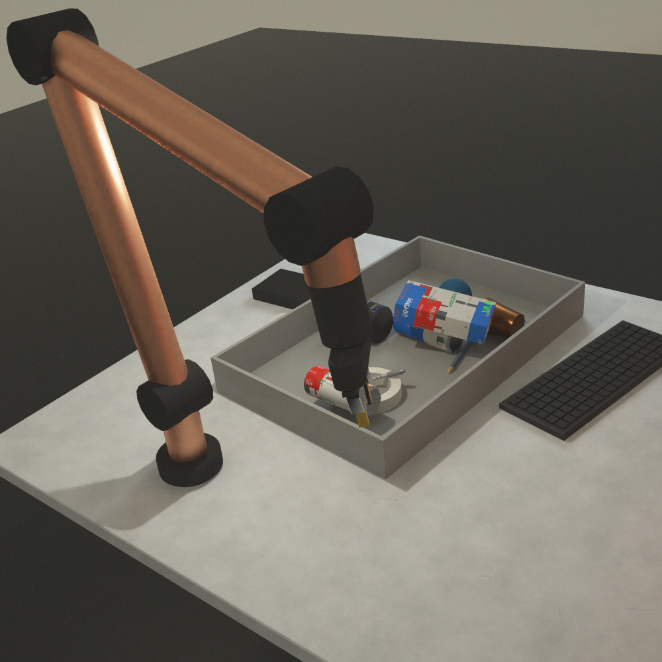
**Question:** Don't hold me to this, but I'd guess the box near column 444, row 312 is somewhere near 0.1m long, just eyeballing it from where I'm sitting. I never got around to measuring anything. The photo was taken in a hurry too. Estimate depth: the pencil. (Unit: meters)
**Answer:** 1.56

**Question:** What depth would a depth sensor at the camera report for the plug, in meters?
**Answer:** 1.49

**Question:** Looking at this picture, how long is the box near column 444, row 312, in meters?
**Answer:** 0.17

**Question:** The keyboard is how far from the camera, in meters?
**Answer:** 1.45

